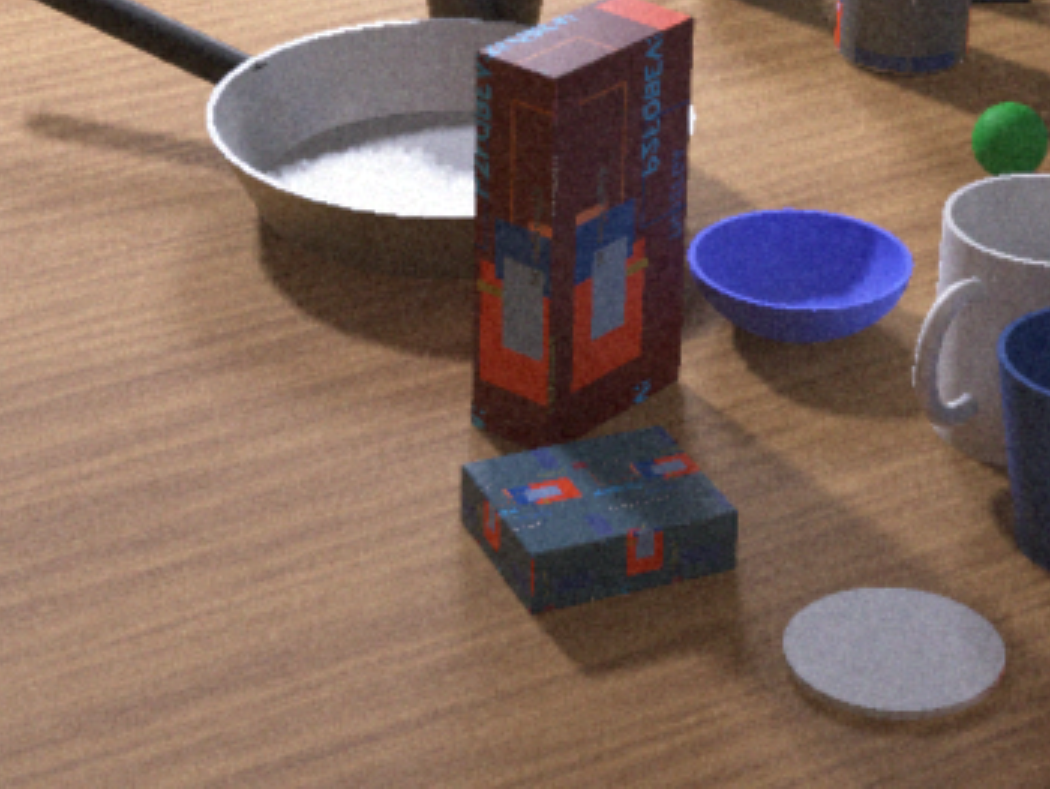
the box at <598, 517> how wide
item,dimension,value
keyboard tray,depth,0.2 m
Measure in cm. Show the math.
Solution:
Distance ≈ 131.6 cm
Endpoints: (479, 542), (720, 494)
Size in pixels = √((720 - 479)² + (542 - 494)²) = 246 px
Focal length ≈ 3260 px
True size = distance · size in pixels / focal length = 131.6 · 246 / 3260 = 9.9 cm
